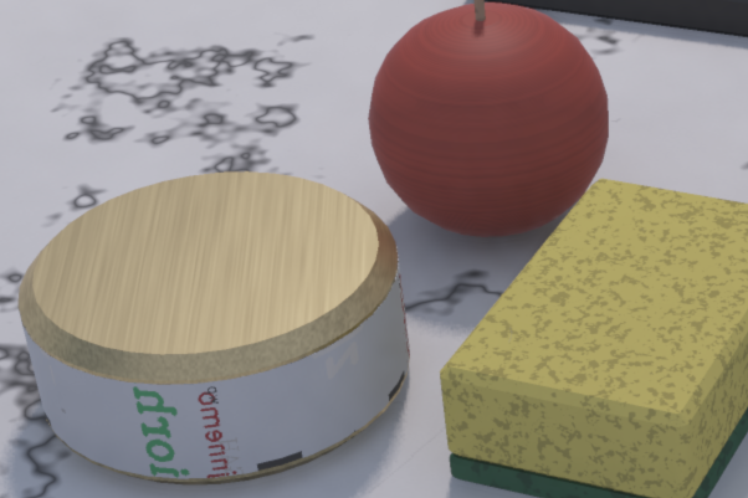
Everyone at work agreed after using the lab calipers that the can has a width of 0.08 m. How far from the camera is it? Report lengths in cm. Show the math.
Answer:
Real size: about 8.0 cm (your figure)
Opposite edges: (32, 365), (401, 291)
Size in the image = sqrt((401 - 32)^2 + (365 - 291)^2) = 376 px
Focal length: about 2190 px
Depth = focal length * real size / size in the image = 2190 * 8.0 / 376 = 46.6 cm
